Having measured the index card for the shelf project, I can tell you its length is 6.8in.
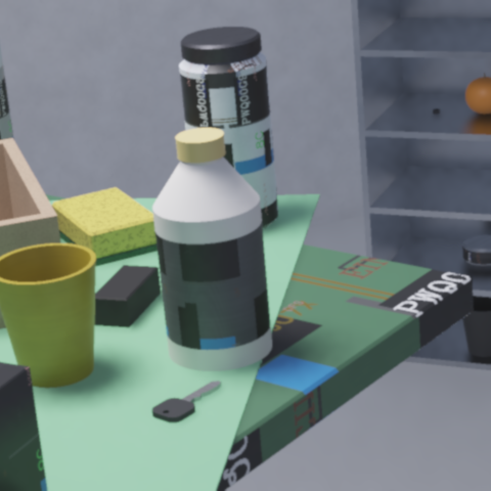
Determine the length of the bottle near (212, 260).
I'd put the bottle near (212, 260) at 6in.

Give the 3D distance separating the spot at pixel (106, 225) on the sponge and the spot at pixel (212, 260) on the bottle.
Looks like 9.1in.

